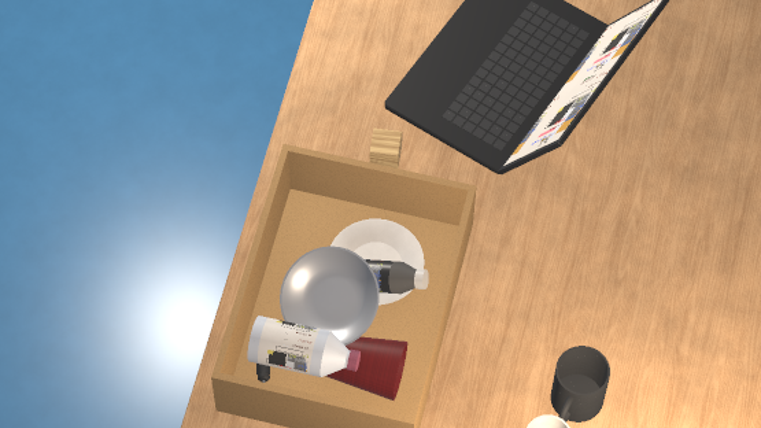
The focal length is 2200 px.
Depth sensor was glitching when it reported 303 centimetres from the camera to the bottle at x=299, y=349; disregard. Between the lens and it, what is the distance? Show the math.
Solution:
Actual size ≈ 6.7 cm
Edges: (299, 372), (309, 327)
Size in the image = √((309 − 299)² + (372 − 327)²) = 46 px
Distance from the camera = focal length × actual size / size in the image = 2200 × 6.7 / 46 = 320.4 cm
